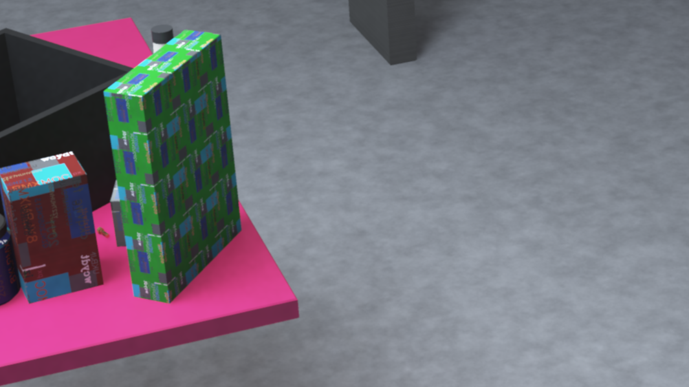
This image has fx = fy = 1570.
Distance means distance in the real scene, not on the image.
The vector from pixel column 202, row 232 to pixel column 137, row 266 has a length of 0.1 m.
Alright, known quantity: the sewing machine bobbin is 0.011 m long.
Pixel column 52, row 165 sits 2 m from the camera.
